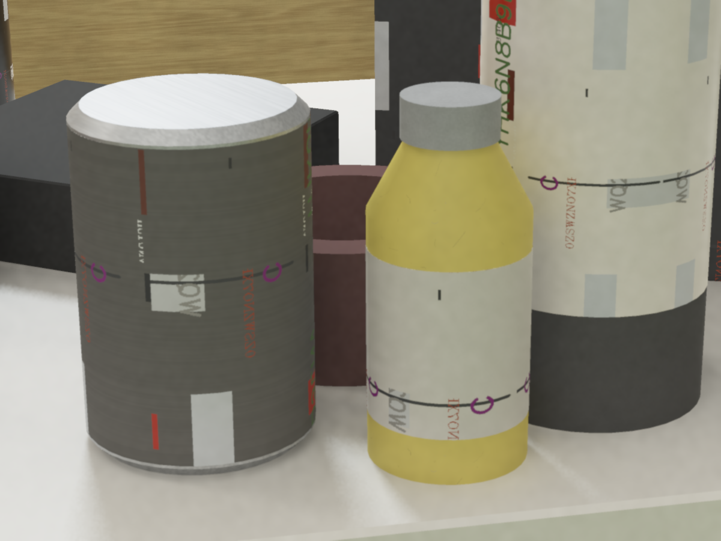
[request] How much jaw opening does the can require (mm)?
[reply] My estimate is 72mm.
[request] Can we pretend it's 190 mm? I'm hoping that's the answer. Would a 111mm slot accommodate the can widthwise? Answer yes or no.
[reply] yes
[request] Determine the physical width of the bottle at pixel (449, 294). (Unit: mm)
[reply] About 50mm.
